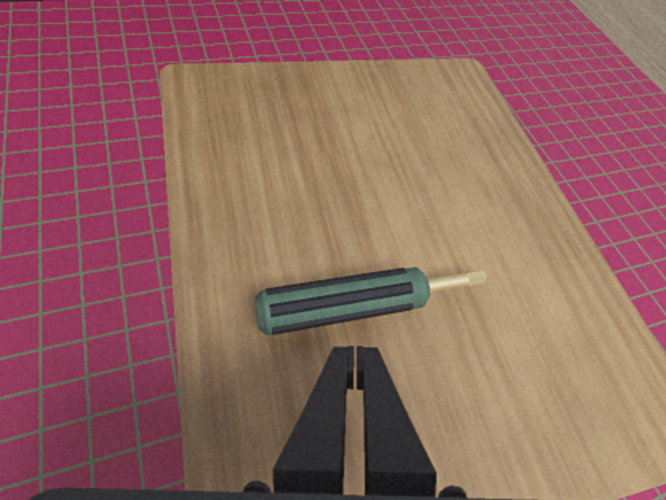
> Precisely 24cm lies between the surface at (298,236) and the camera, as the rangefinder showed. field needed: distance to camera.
24cm.
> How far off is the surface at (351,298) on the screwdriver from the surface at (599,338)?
Straight line: 13.2cm.
